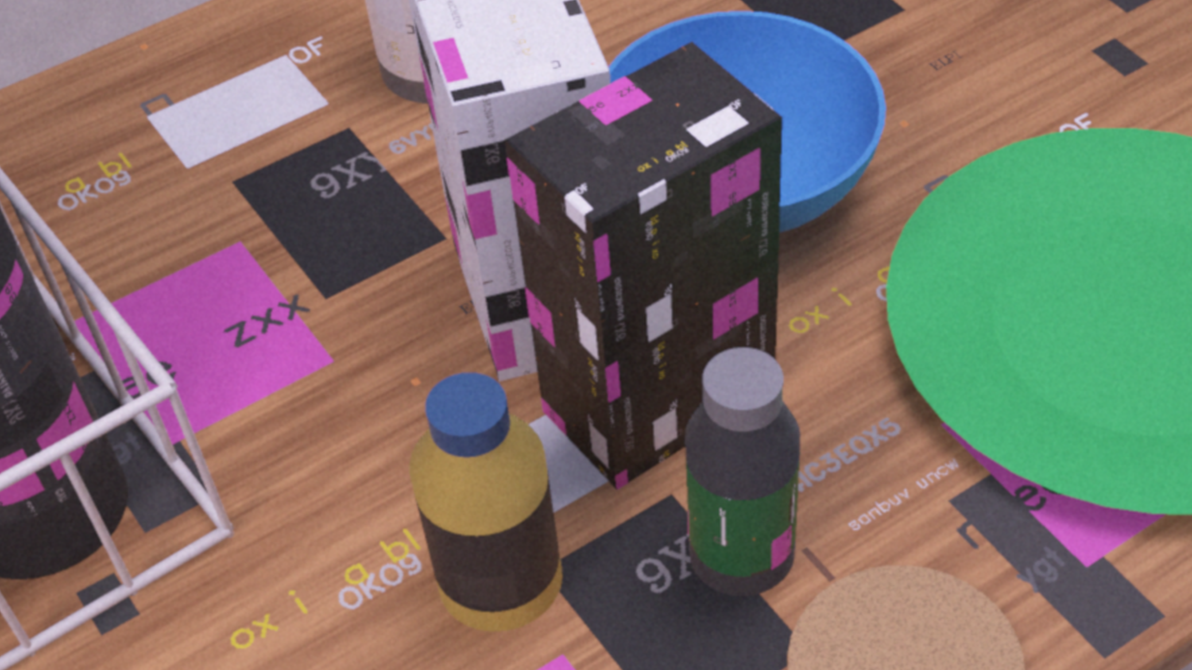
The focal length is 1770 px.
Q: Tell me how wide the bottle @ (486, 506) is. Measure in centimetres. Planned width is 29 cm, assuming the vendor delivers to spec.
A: approx. 5.1 cm
